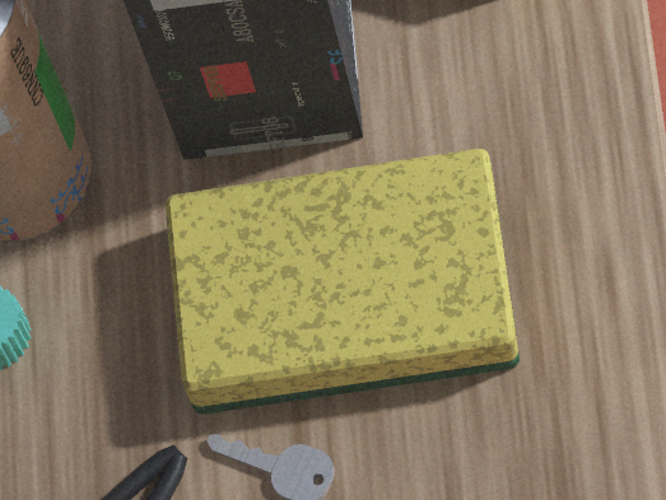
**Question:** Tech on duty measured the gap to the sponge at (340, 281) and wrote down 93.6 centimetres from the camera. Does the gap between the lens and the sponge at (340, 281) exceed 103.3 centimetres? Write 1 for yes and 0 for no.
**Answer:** 0

